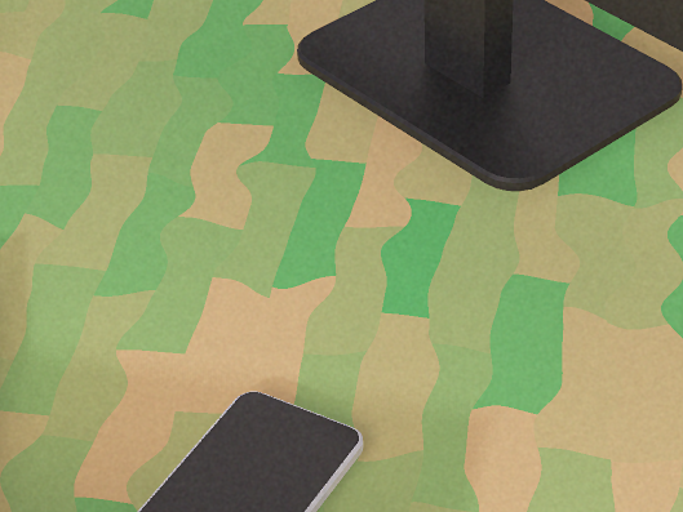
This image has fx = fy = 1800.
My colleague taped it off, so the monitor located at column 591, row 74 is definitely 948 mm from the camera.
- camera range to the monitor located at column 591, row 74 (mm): 948
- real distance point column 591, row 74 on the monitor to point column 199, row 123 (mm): 209
